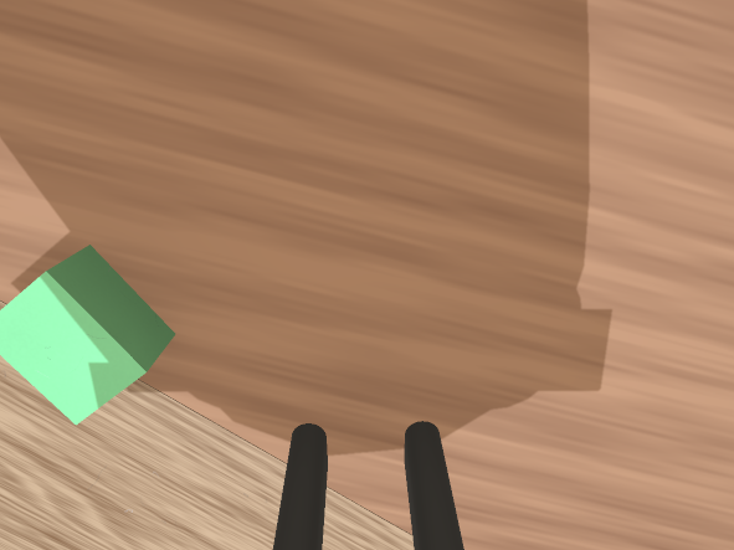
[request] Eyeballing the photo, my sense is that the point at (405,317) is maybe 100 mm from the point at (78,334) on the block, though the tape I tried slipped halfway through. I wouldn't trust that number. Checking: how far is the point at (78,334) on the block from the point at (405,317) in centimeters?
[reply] 7.5 cm.
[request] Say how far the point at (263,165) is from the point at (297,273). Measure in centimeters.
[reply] 2.7 cm.
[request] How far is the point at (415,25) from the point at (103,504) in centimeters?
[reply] 15.3 cm.
